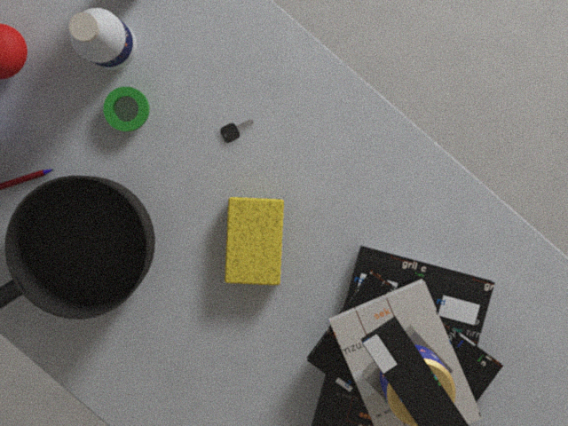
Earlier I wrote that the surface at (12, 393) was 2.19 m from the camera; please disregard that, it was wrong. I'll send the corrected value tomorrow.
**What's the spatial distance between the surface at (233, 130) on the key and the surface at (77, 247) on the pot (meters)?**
0.24

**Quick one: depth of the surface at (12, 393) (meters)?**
2.47

